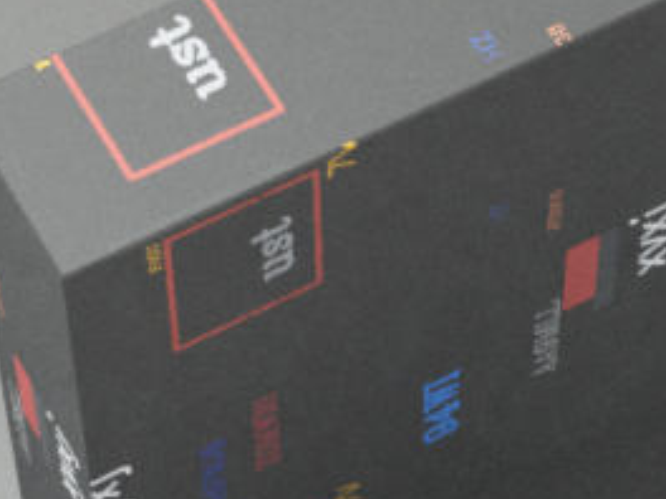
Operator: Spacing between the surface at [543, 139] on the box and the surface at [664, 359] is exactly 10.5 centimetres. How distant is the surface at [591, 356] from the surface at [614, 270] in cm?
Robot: 2.8 centimetres
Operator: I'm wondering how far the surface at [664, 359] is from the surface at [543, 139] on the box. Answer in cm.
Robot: According to the information above, 10.5 centimetres.
